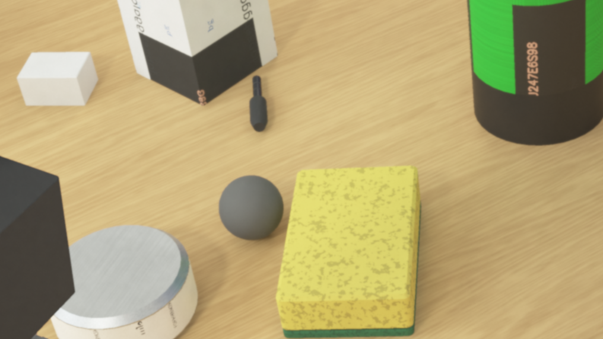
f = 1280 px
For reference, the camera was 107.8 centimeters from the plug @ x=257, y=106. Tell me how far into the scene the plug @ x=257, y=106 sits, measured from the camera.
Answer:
107.8 centimeters
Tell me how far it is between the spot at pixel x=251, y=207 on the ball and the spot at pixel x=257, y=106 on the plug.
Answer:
16.3 centimeters
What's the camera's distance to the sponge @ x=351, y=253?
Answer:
88.3 centimeters
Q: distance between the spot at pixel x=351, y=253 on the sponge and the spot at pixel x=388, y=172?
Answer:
9 centimeters
